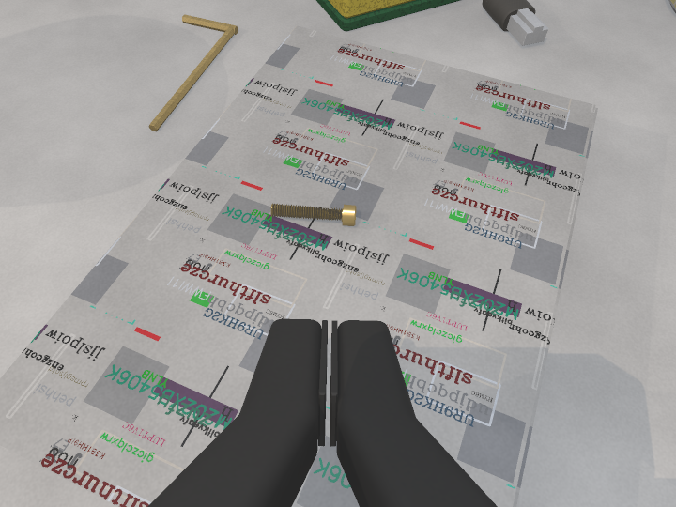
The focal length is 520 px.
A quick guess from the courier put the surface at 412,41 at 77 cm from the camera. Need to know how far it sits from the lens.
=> Roughly 24.4 cm.
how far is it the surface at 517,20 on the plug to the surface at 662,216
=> Roughly 11.4 cm.
